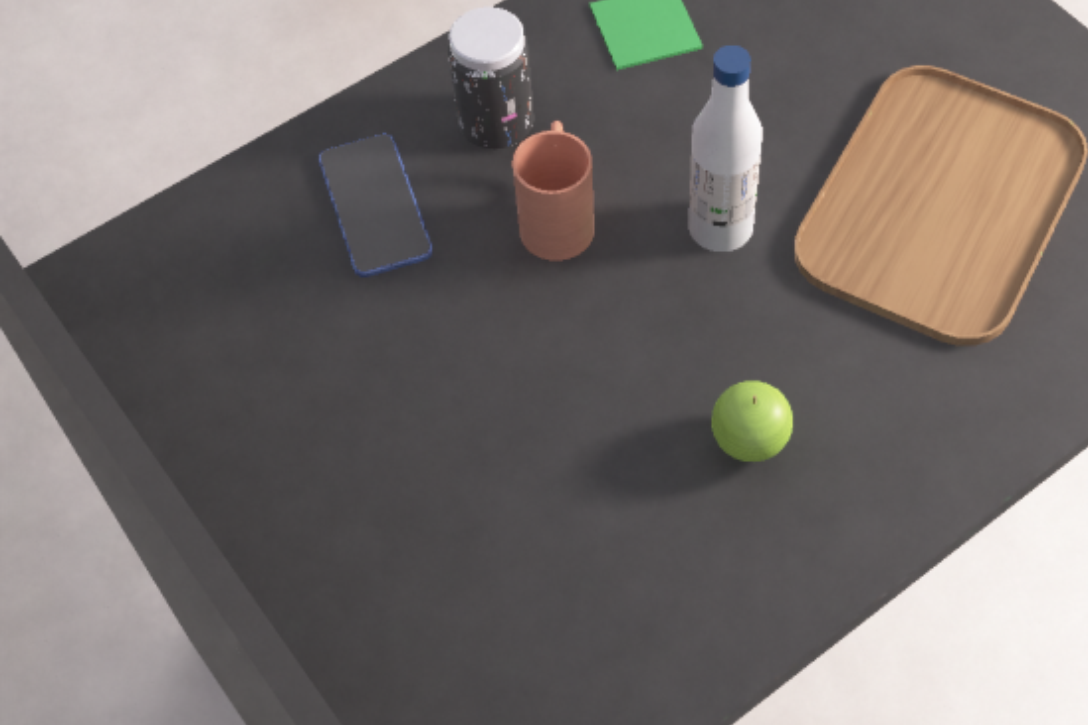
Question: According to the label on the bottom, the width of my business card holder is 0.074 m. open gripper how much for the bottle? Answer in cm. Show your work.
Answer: Distance ≈ 142.0 cm
Edge pixels: (691, 146), (761, 150)
Apparent size = √((761 − 691)² + (150 − 146)²) = 70 px
Focal length ≈ 1670 px
Physical size = distance × apparent size / focal length = 142.0 × 70 / 1670 = 6.0 cm
